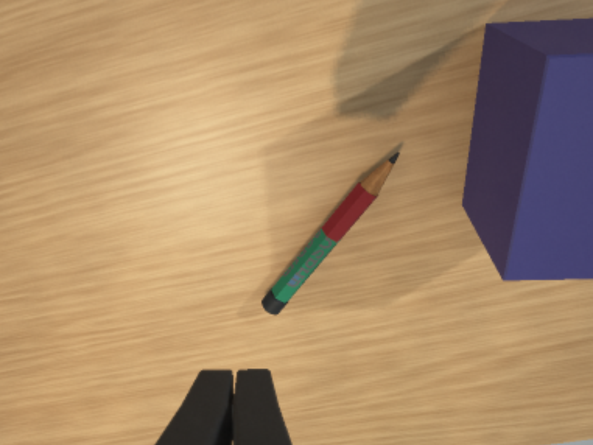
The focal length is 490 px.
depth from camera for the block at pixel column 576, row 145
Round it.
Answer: 14 cm
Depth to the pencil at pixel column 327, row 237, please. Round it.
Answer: 22 cm
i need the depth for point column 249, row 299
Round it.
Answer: 25 cm
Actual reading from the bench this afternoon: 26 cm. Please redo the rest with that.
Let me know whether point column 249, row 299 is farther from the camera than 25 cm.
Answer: yes
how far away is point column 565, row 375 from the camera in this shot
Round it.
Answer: 28 cm
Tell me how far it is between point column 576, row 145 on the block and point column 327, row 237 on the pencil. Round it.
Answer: 11 cm
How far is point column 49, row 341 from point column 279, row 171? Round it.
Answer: 17 cm
